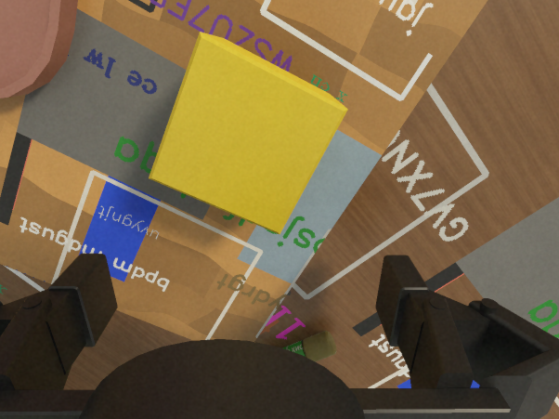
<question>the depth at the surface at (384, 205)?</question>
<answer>It's 15.4 centimeters away.</answer>
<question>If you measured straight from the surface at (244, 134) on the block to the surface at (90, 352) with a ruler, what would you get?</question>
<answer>16.2 centimeters</answer>
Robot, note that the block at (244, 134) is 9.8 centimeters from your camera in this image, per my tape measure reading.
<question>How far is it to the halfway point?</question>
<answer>Going by the figure you gave, it's 4.9 centimeters.</answer>
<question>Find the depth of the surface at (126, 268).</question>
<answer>16.7 centimeters.</answer>
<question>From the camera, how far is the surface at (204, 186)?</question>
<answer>That's 10.4 centimeters.</answer>
